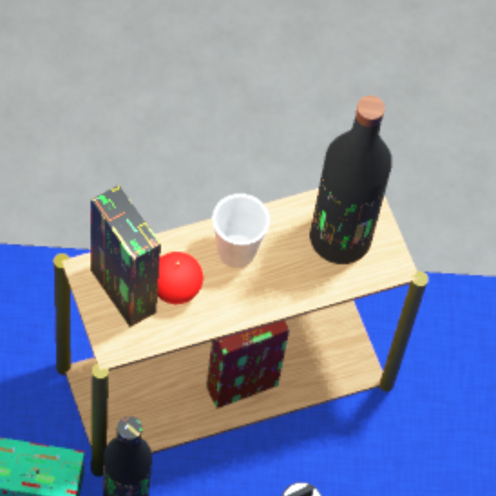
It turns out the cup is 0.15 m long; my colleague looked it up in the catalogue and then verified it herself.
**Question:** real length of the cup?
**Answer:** 0.15 m

